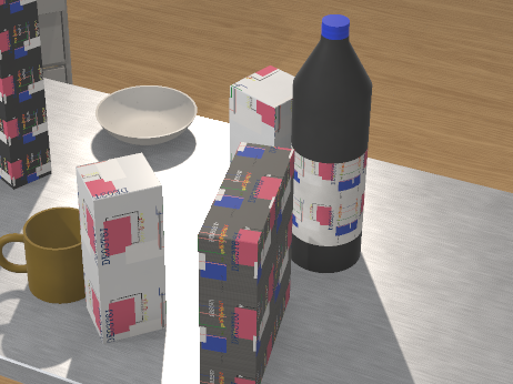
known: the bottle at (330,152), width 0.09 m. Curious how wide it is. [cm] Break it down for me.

Real span = 9.0 cm (given)
There's nothing to calculate: the width is 9.0 cm.
